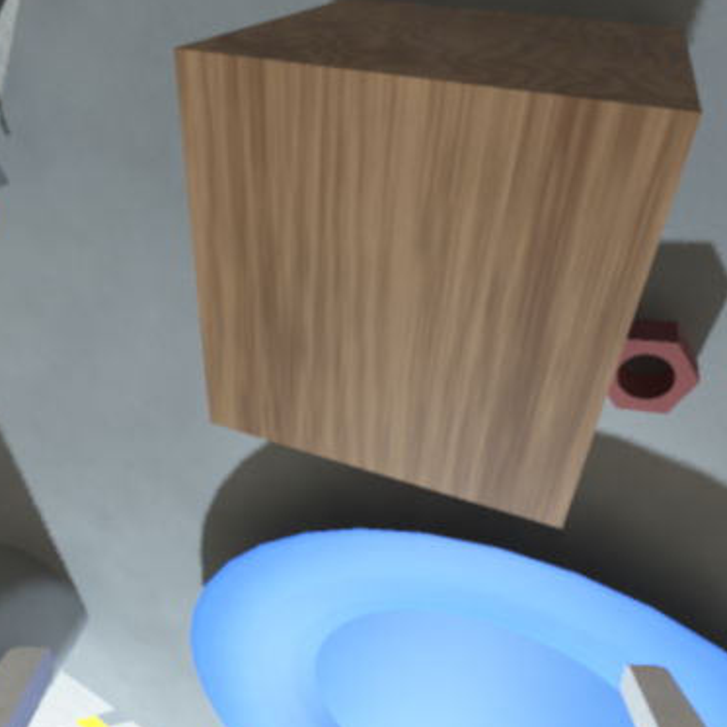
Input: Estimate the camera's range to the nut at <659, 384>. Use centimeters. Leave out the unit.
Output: 14
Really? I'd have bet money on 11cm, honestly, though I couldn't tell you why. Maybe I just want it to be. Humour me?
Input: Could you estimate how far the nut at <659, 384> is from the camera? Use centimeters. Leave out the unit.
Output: 14
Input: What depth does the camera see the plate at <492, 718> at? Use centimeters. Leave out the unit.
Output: 22
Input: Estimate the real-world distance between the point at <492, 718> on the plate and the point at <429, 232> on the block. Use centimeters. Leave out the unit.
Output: 19
